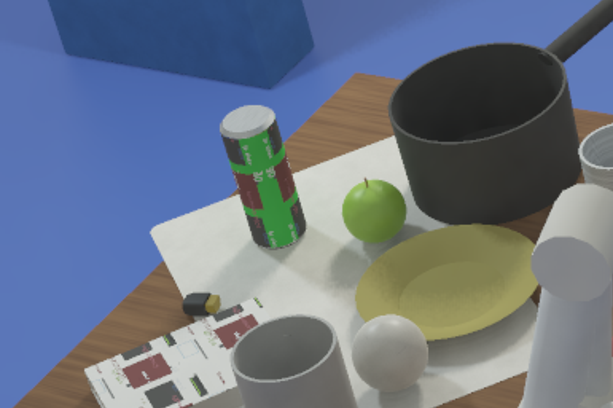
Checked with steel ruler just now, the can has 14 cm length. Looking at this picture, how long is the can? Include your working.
Physical span ≈ 14.0 cm (from the question)
No estimate is needed, so the answer is 14.0 cm.
